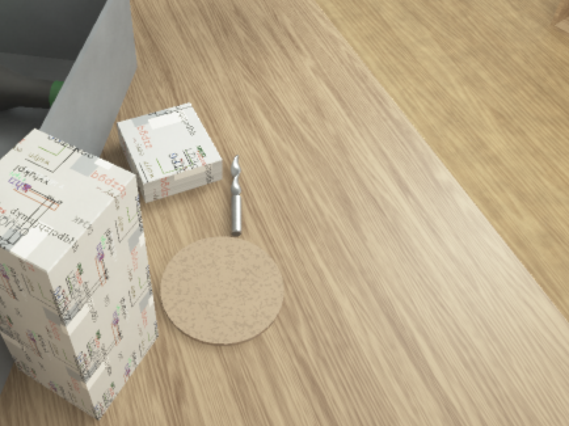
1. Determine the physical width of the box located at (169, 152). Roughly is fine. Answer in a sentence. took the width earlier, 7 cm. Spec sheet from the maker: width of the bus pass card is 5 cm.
The box located at (169, 152) measures 7 cm across.
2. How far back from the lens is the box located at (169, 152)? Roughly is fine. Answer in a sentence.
In camera coordinates, the box located at (169, 152) has a depth of 54 cm.
